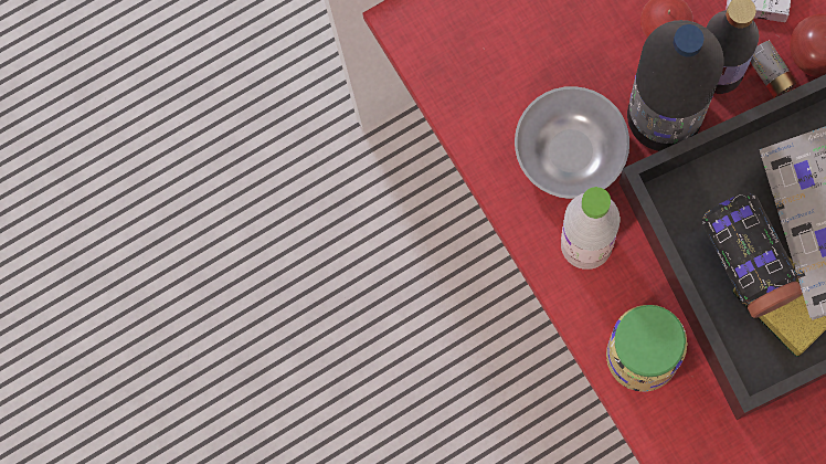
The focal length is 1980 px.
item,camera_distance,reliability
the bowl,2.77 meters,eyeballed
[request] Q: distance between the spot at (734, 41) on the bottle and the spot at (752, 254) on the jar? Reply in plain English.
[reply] They're about 0.23 meters apart.
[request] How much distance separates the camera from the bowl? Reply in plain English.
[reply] Around 2.3 meters.
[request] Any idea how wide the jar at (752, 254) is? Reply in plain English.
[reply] I'd say 0.07 meters.
